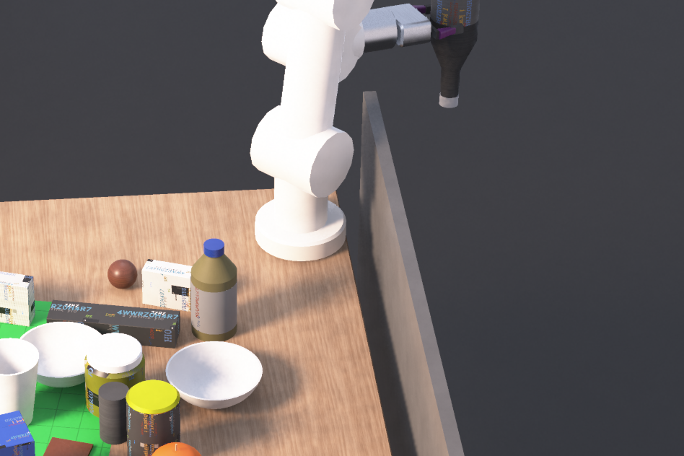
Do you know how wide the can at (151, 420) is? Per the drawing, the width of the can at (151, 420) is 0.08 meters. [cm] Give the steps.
Real span ~ 8.0 cm (as stated)
Answer: 8.0 cm
